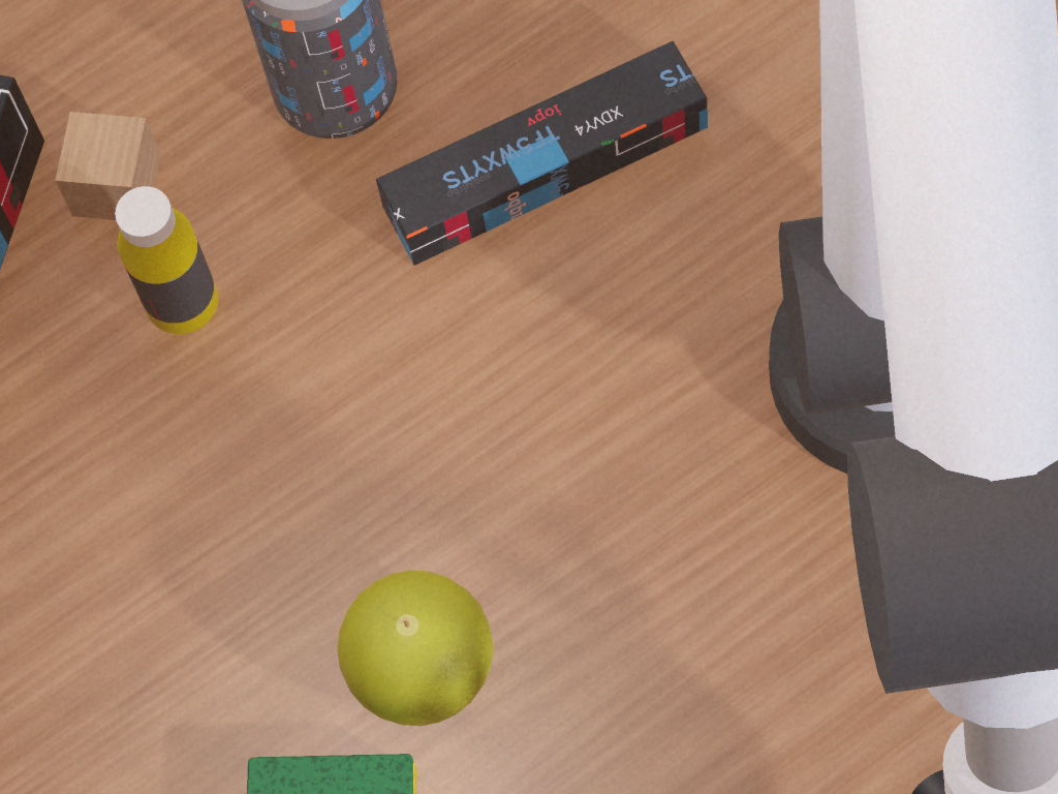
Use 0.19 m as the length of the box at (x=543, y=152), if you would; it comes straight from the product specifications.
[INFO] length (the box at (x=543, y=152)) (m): 0.19
